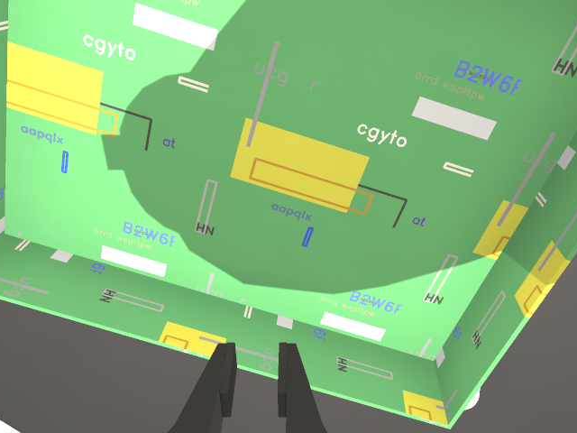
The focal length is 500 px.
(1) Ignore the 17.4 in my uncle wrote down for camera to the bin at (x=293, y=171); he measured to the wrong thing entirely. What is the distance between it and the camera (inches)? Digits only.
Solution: 11.4
